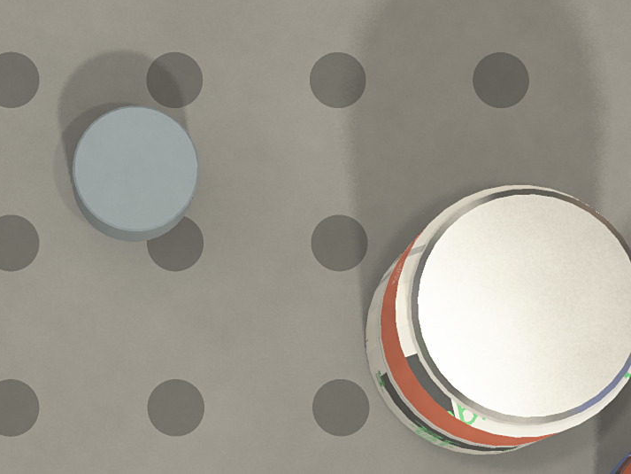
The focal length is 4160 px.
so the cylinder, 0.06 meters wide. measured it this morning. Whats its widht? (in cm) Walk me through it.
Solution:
Actual size = 6.0 cm (given)
So the width is 6.0 cm.
